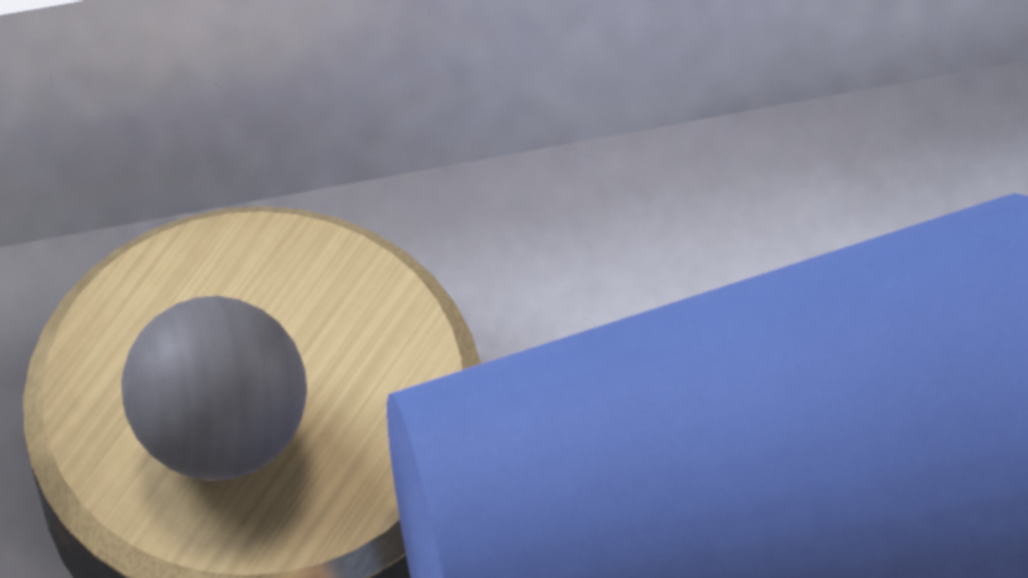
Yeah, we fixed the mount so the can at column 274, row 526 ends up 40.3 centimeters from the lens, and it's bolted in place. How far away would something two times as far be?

80.6 centimeters

